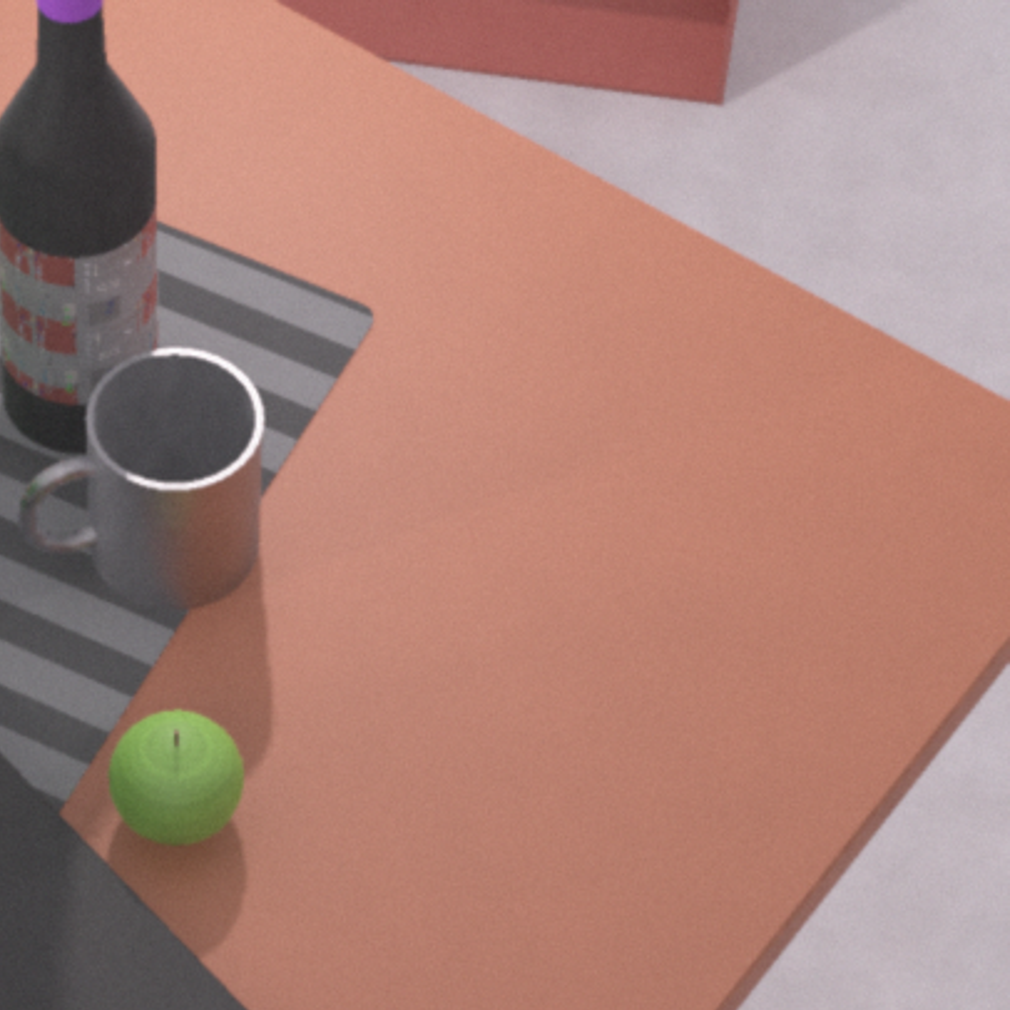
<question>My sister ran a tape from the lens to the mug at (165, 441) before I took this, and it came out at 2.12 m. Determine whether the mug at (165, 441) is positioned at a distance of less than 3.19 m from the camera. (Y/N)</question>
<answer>Y</answer>
